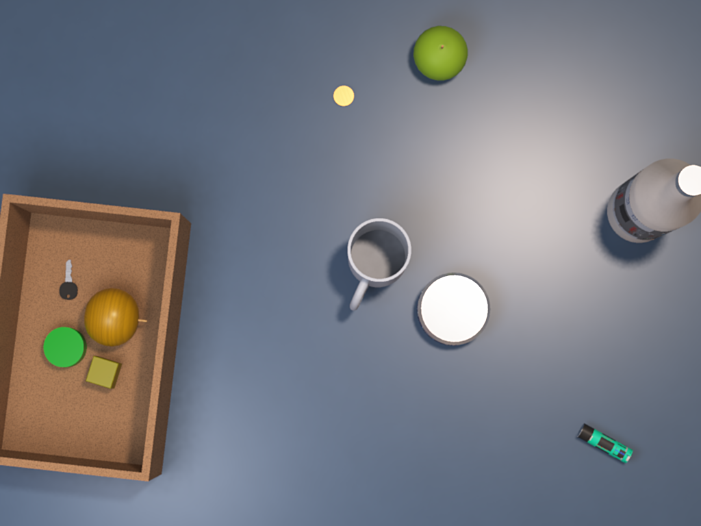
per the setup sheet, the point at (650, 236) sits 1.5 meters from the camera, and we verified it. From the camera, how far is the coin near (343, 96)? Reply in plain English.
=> The depth is 1.58 meters.
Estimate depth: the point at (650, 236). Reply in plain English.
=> It's 1.5 meters away.
